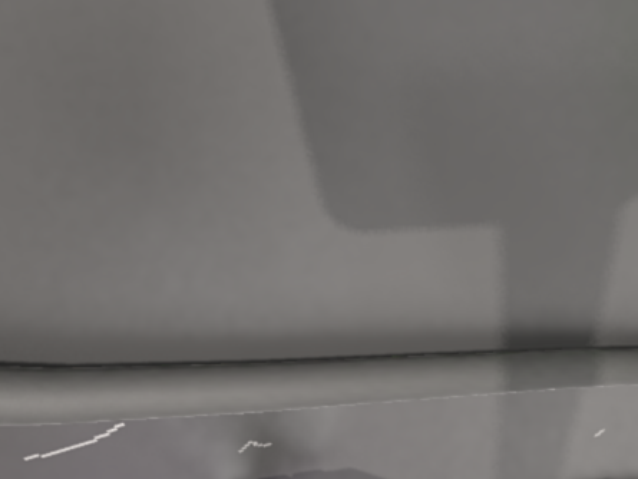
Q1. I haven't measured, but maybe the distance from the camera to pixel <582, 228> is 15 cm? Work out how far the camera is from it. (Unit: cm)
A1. The distance between the lens and pixel <582, 228> is 7.8 cm.

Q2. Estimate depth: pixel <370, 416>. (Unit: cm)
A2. The z-distance from the camera to pixel <370, 416> is 10.1 cm.

